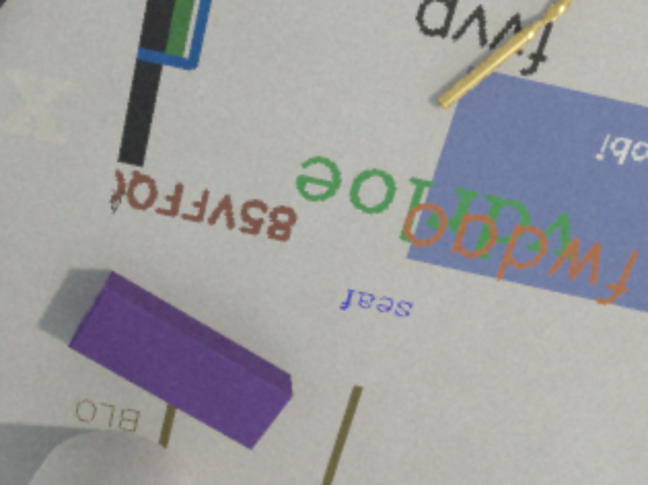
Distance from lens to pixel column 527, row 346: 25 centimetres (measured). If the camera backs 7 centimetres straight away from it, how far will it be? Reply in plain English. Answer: It works out to 32 centimetres.
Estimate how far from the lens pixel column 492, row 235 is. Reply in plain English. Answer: The camera is separated from pixel column 492, row 235 by 23.8 centimetres.
